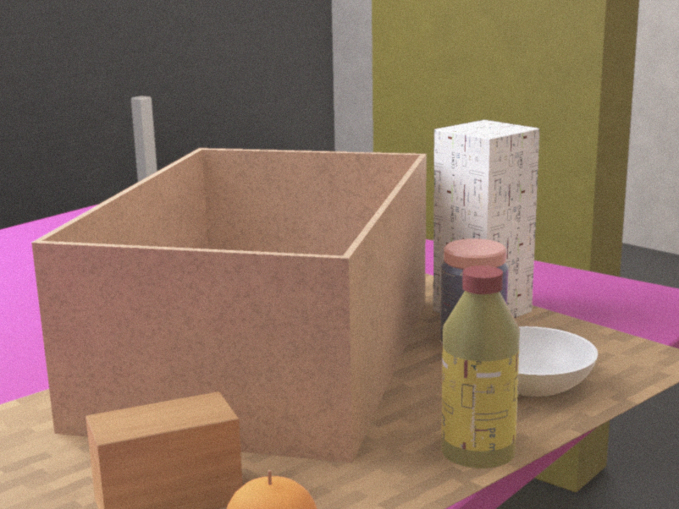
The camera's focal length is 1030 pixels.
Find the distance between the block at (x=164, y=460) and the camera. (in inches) 28.3 in.
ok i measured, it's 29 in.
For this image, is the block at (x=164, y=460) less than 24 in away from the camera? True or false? False.
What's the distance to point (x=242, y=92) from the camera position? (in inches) 189.2 in.
